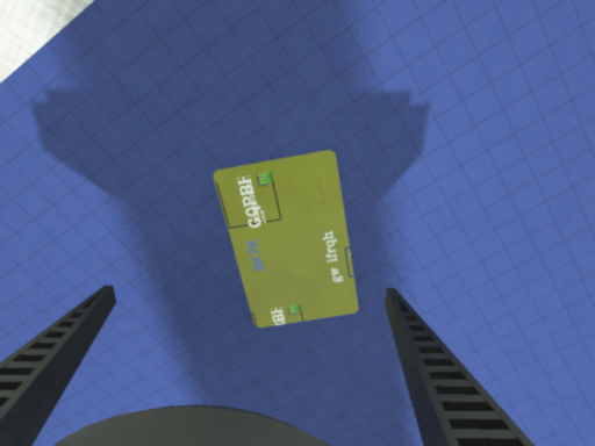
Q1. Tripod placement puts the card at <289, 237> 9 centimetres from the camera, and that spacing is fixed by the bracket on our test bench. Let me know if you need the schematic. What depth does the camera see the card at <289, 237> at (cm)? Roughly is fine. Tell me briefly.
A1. 9 centimetres from the camera.

